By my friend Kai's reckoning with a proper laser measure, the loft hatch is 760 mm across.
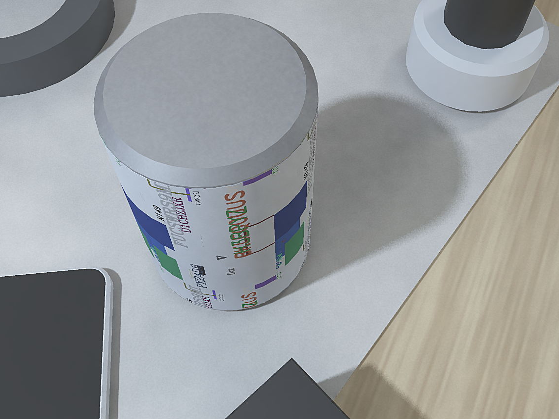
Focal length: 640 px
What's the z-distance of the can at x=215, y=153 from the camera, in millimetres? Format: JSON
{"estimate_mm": 194}
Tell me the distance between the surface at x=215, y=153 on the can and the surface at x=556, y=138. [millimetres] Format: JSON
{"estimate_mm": 217}
